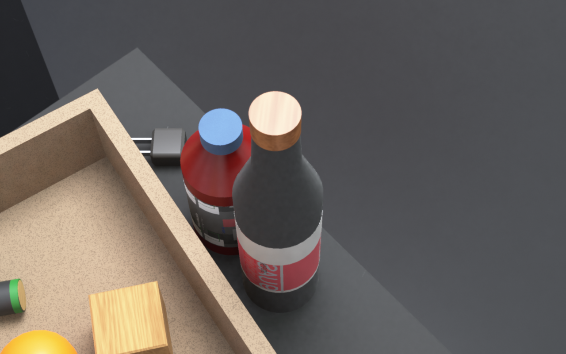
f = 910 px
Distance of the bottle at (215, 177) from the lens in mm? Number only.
639
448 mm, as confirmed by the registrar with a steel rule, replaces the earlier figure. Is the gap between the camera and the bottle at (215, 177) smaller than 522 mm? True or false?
true
